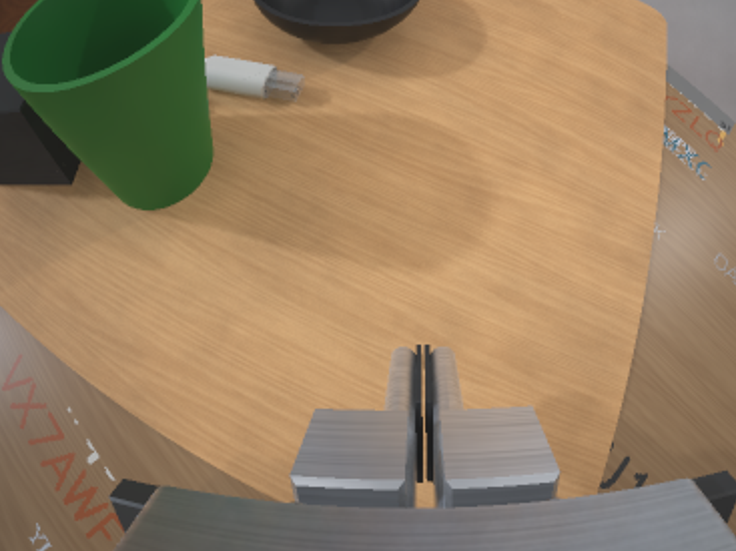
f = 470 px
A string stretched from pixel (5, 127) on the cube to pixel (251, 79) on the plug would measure 11.2 centimetres.
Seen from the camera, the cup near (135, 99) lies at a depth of 12 centimetres.
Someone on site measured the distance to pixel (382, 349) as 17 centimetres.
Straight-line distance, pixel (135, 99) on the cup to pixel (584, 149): 20 centimetres.
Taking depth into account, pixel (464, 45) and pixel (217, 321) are 19.3 centimetres apart.
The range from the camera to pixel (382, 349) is 17 centimetres.
